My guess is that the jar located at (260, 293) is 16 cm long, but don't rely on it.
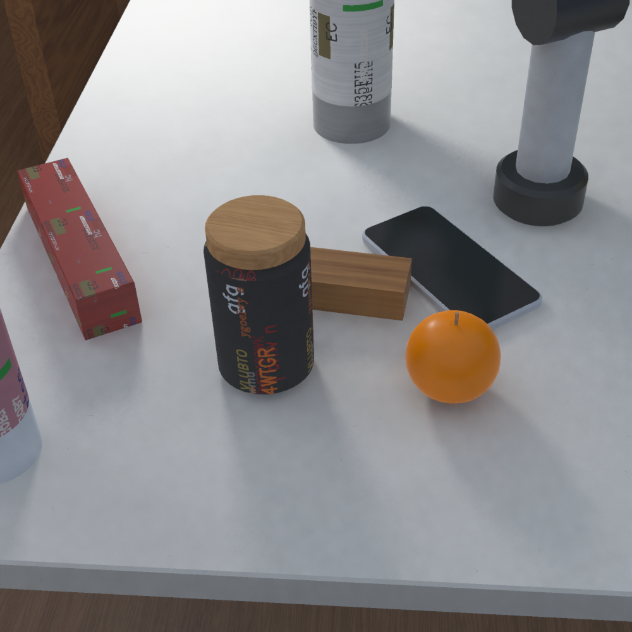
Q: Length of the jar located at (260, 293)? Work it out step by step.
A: Distance ≈ 63.8 cm
Opposite edges: (255, 195), (262, 393)
Apparent span = √((262 − 255)² + (393 − 195)²) = 198 px
Focal length ≈ 950 px
Physical span = distance × apparent span ÷ focal length = 63.8 × 198 ÷ 950 = 13.3 cm
